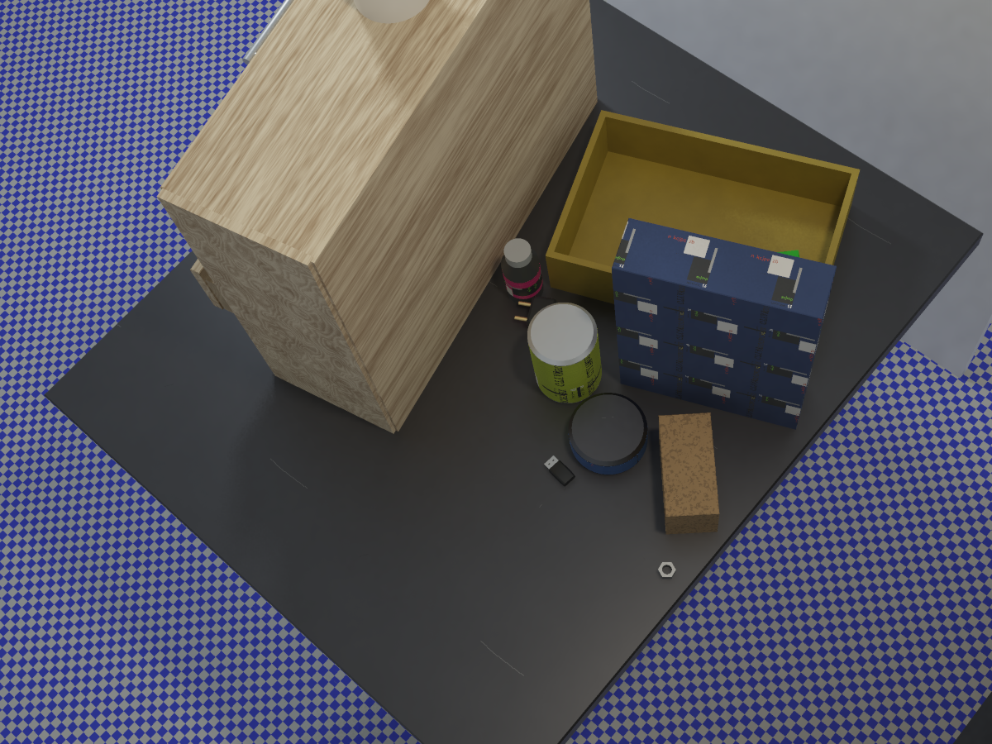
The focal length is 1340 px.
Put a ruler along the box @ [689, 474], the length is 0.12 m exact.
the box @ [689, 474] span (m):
0.12
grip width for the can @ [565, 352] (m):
0.07
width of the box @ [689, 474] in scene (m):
0.05
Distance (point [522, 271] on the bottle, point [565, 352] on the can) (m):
0.13
